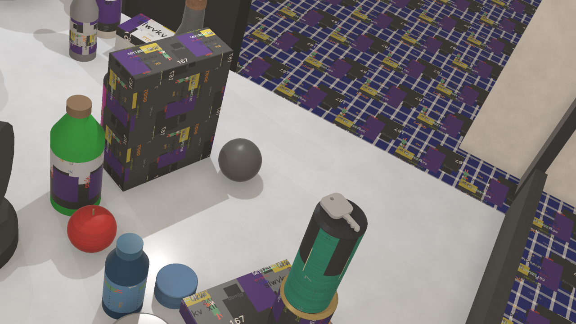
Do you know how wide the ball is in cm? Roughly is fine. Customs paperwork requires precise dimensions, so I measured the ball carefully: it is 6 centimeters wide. That's given as 6 centimeters.
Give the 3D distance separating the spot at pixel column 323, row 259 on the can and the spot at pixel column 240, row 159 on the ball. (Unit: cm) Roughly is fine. Straight line: 35 centimeters.
